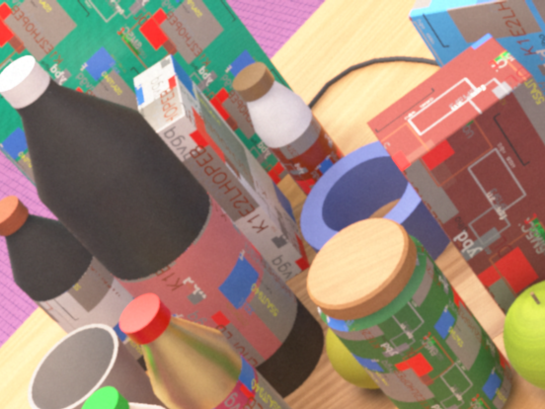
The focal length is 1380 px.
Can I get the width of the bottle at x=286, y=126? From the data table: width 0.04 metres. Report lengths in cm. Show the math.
Actual span ≈ 4.0 cm (given)
Answer: 4.0 cm
